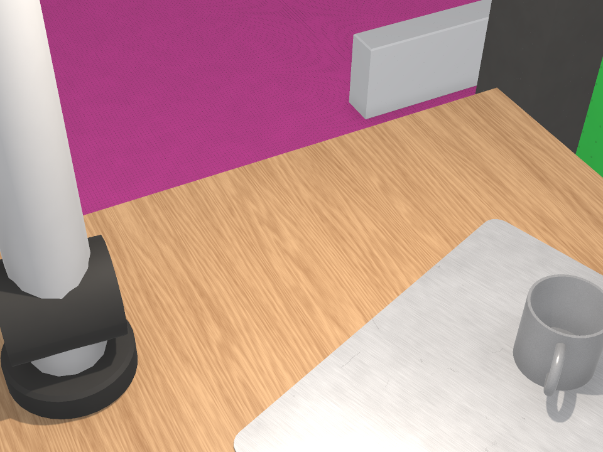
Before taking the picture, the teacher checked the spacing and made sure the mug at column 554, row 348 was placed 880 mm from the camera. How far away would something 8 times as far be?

That would be 7040 mm.

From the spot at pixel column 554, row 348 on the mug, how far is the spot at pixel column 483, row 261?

Between the spot at pixel column 554, row 348 on the mug and the spot at pixel column 483, row 261, the distance is 186 mm.

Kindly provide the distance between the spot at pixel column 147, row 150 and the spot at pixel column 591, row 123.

The straight-line distance between the spot at pixel column 147, row 150 and the spot at pixel column 591, row 123 is 1262 mm.

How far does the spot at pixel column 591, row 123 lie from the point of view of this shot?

The camera depth at the spot at pixel column 591, row 123 is 1463 mm.

